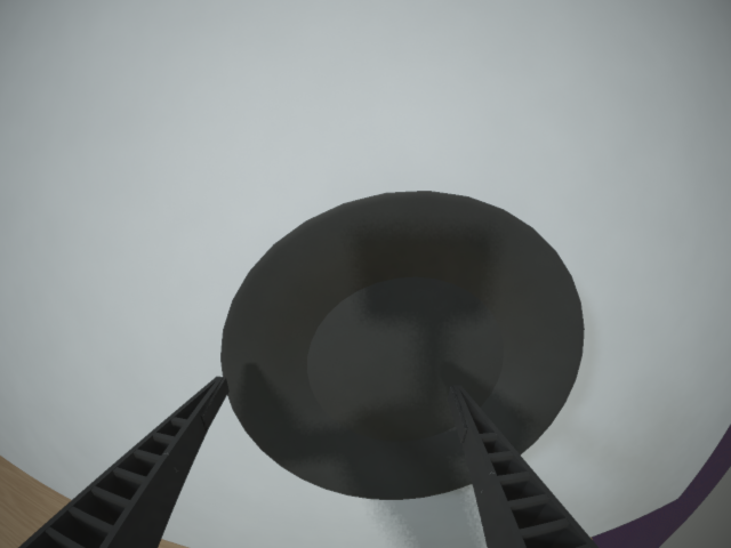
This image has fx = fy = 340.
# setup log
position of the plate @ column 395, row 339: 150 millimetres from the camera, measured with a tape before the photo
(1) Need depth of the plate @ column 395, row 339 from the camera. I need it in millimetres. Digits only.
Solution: 150
